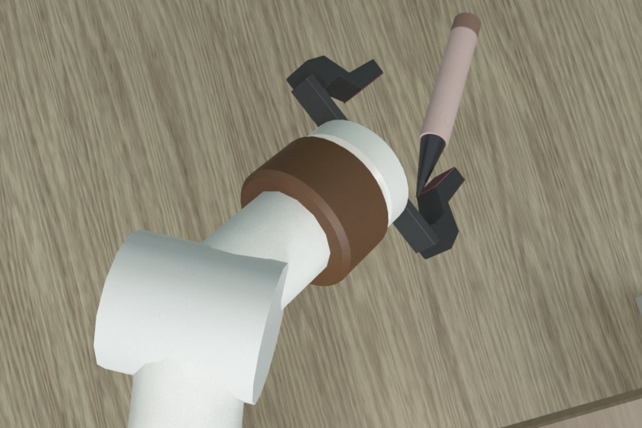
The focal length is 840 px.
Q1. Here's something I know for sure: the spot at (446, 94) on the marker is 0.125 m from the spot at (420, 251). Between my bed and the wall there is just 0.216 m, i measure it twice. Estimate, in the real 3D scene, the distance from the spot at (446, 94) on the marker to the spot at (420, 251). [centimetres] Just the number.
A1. 12.5

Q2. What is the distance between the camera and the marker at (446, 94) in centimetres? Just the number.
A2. 64.1

